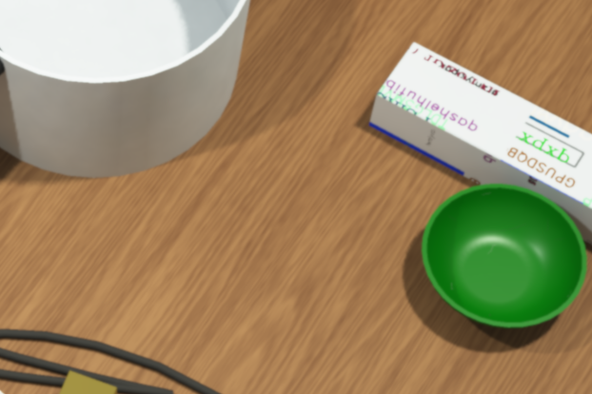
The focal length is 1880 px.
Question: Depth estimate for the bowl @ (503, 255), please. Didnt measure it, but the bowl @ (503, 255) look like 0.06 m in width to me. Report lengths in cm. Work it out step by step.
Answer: True span ≈ 10.1 cm
Edge pixels: (423, 256), (586, 256)
Apparent span = 586 − 423 = 163 px
Distance from the camera = focal length × true span / apparent span = 1880 × 10.1 / 163 = 116.5 cm
